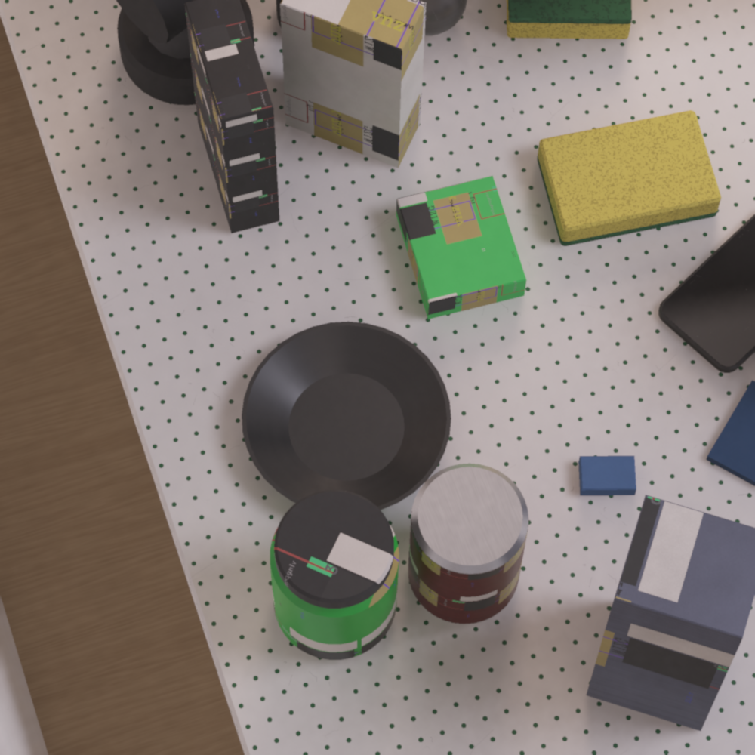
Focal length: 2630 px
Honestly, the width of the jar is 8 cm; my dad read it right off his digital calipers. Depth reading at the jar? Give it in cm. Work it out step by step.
Physical size = 8.0 cm (given)
Edges: (271, 574), (397, 574)
Apparent size = 397 - 271 = 126 px
Distance = focal length * physical size / apparent size = 2630 * 8.0 / 126 = 167.0 cm
